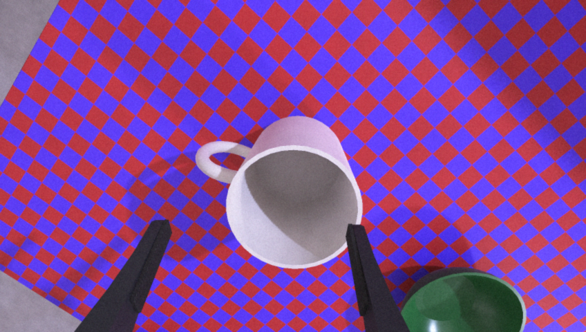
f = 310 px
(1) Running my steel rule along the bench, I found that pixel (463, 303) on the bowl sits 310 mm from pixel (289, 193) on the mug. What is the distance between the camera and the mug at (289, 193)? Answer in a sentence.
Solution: The camera is 418 mm from the mug at (289, 193).
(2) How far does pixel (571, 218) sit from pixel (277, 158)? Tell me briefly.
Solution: 402 mm
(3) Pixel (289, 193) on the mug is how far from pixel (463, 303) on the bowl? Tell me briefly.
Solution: 310 mm
